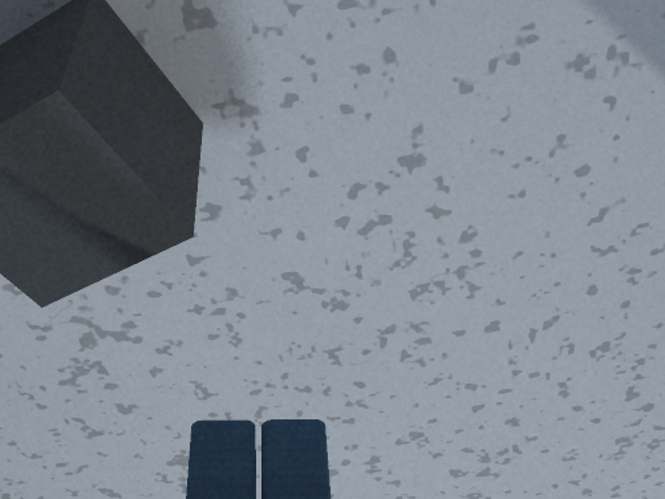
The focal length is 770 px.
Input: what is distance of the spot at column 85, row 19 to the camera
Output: 4.4 inches
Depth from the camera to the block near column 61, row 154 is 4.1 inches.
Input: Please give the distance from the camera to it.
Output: 4.1 inches
